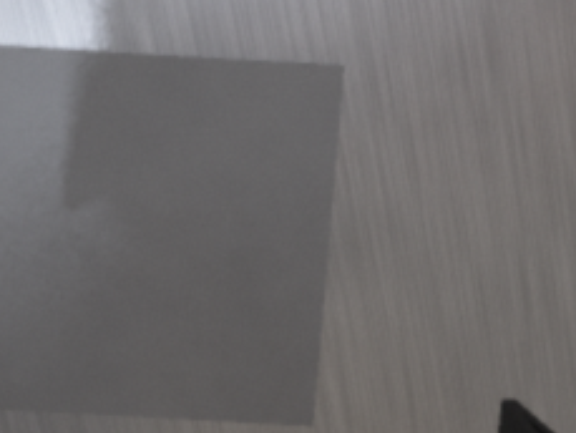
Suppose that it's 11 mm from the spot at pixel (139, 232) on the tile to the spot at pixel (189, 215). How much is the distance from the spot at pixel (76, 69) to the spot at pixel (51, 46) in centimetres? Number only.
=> 0.7
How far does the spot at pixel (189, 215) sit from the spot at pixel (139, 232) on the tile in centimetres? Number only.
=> 1.1
